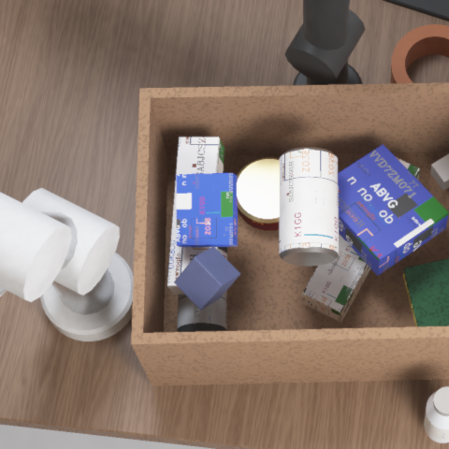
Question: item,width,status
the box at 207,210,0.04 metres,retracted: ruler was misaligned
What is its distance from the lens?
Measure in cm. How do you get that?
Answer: Physical size ≈ 6.9 cm
Edges: (176, 210), (237, 210)
Apparent size = 237 − 176 = 61 px
Focal length ≈ 1560 px
Distance from the camera = focal length × physical size / apparent size = 1560 × 6.9 / 61 = 176.5 cm
